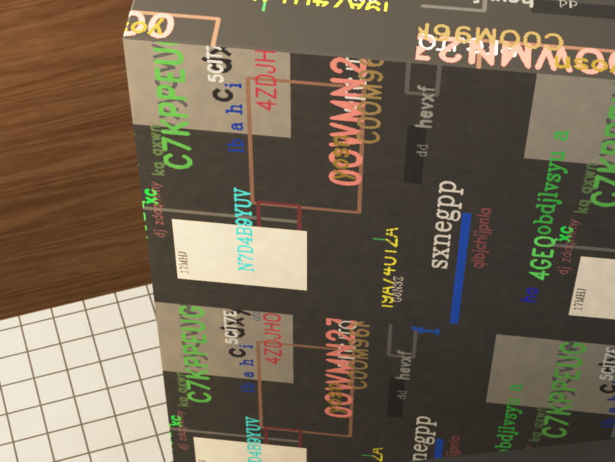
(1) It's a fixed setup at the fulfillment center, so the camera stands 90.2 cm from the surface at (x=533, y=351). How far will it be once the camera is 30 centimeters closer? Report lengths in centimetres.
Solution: 60.2 centimeters.
